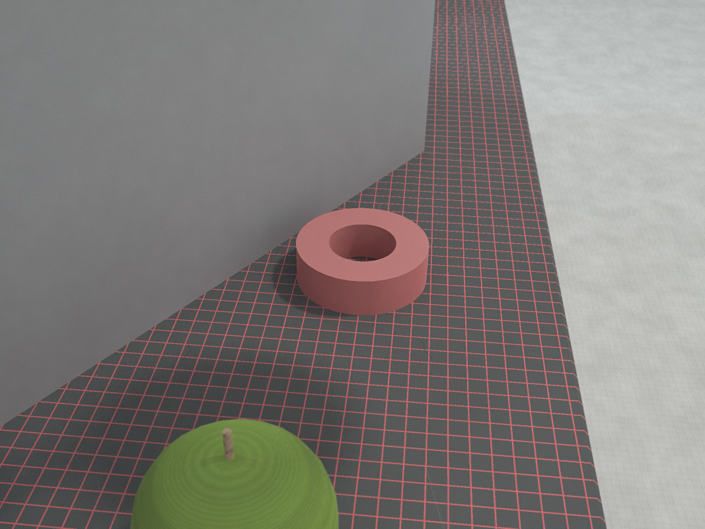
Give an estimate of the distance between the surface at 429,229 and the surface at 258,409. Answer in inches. 6.1 inches
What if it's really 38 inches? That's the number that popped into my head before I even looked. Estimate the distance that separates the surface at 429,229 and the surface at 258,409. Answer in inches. 6.1 inches
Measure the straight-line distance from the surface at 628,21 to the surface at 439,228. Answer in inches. 104.1 inches
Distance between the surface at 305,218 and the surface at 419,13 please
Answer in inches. 5.1 inches
